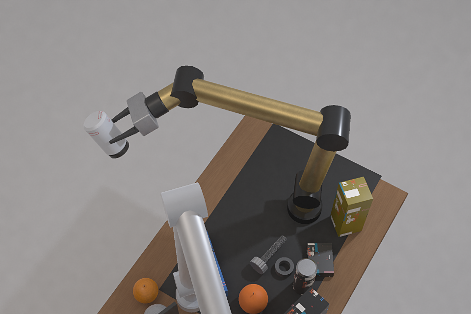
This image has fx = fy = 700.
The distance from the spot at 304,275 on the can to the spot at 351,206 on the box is 21 centimeters.
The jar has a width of 6 centimeters.
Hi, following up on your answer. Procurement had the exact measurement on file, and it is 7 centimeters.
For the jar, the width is 7 centimeters.
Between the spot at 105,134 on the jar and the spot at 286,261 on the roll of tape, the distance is 64 centimeters.
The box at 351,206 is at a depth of 196 centimeters.
